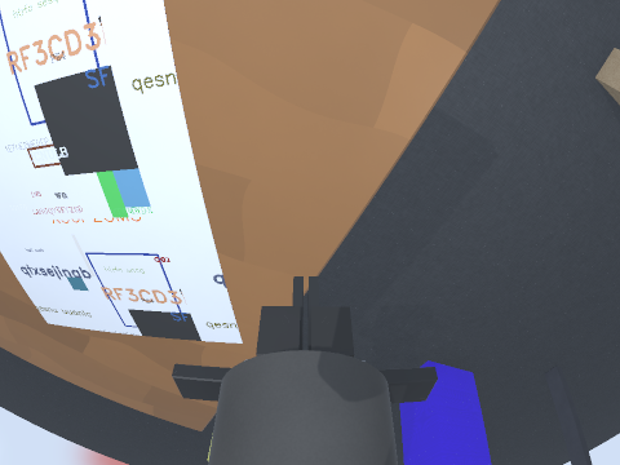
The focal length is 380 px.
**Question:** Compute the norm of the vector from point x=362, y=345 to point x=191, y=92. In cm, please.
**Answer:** 151.2 cm.

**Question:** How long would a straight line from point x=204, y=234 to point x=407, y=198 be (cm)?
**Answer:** 94.2 cm.

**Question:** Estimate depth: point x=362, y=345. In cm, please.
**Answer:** 155 cm.

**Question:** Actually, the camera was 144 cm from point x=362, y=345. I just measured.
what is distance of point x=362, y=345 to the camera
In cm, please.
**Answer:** 144 cm.

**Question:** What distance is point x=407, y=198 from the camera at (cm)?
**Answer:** 101.4 cm.

